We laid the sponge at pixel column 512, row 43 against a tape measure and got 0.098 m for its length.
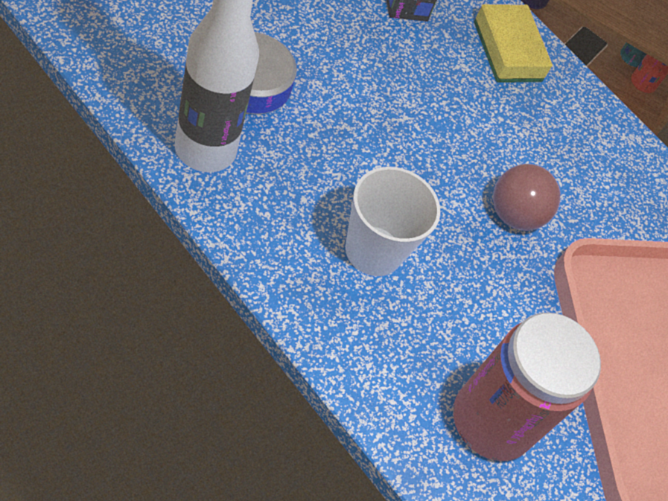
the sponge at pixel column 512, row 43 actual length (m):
0.098
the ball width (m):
0.065
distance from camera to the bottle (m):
0.798
